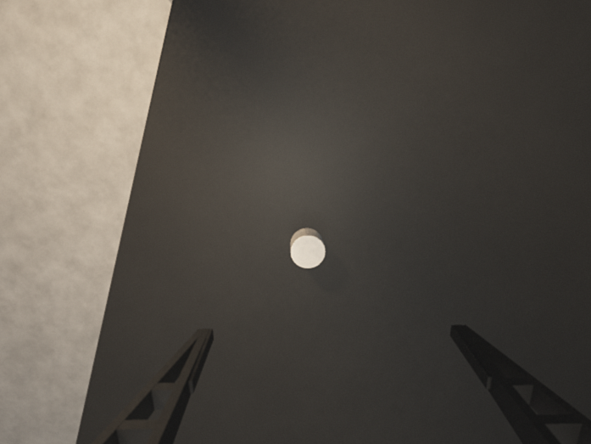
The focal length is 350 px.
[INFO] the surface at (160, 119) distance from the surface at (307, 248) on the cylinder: 6.3 inches.
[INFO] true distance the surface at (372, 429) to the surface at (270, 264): 8.3 inches.
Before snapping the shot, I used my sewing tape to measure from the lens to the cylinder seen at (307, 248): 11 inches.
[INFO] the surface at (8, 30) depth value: 36 inches.
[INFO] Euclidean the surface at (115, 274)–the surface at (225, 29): 8.6 inches.
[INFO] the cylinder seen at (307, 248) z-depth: 11 inches.
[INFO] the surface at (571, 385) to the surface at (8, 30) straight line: 52.6 inches.
